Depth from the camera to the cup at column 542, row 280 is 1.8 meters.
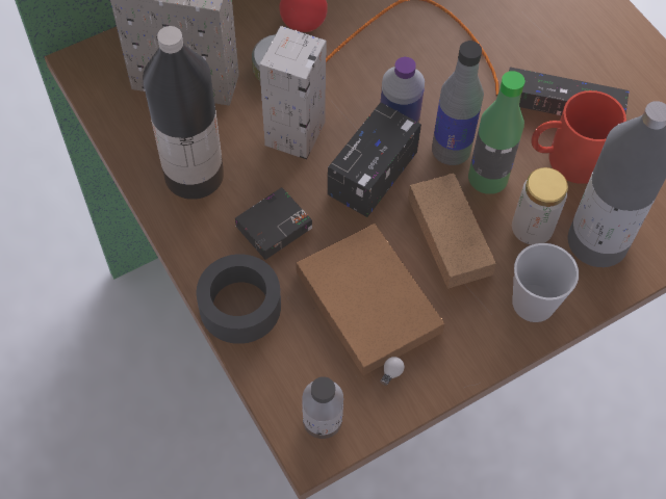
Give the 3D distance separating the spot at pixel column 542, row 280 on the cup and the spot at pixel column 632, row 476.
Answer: 1 meter
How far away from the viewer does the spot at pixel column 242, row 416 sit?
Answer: 2.7 meters
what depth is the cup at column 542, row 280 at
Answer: 1.8 meters
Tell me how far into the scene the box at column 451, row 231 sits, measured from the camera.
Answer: 1.8 meters
